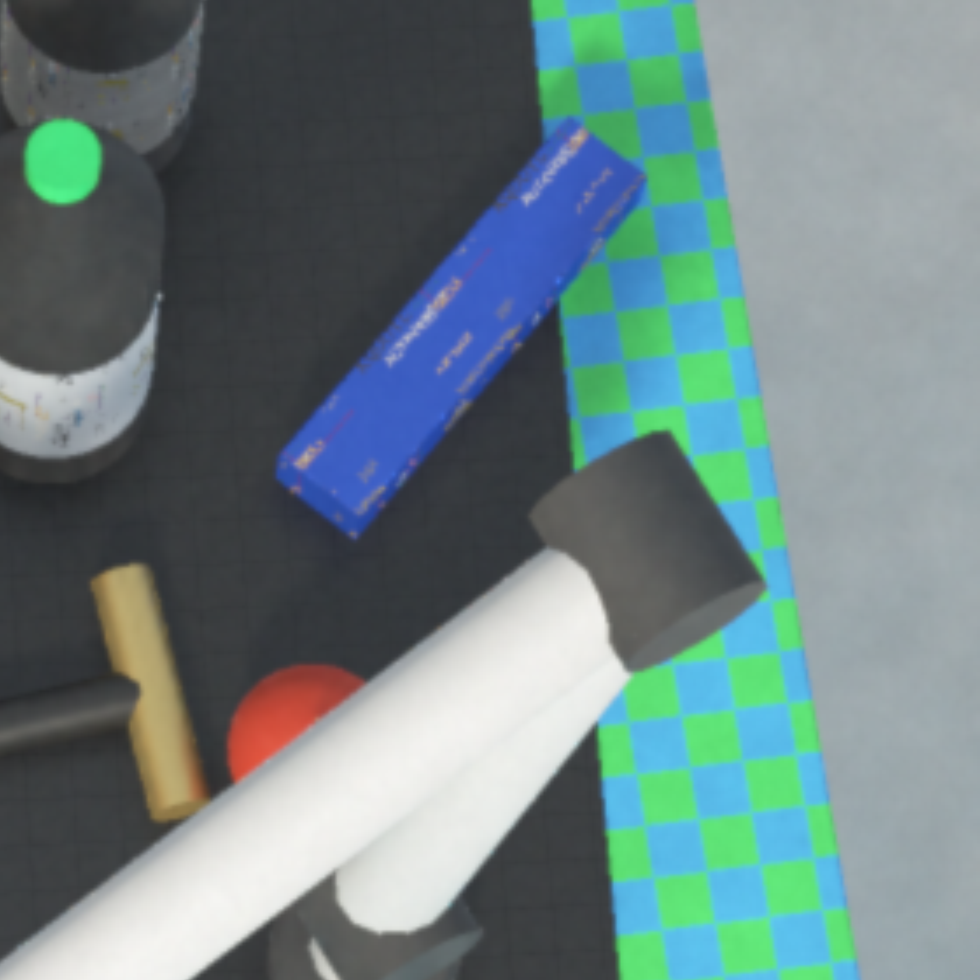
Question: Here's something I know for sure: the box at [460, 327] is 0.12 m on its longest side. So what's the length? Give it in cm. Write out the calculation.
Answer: True span = 12.0 cm (given)
There's nothing to calculate: the length is 12.0 cm.
